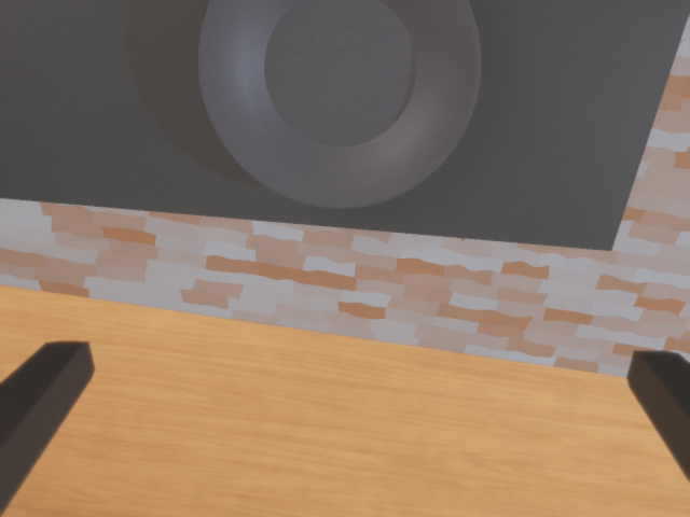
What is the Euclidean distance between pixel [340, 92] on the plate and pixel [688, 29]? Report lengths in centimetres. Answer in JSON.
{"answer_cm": 21.9}
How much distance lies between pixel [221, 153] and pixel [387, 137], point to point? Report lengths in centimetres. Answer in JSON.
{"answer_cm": 11.4}
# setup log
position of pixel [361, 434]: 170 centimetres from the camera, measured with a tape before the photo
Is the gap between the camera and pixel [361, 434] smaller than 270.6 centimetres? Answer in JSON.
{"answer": true}
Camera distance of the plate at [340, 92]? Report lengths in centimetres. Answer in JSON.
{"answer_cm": 40.4}
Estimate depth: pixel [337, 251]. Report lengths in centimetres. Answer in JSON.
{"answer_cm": 46.6}
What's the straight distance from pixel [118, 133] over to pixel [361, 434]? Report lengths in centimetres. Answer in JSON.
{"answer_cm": 143}
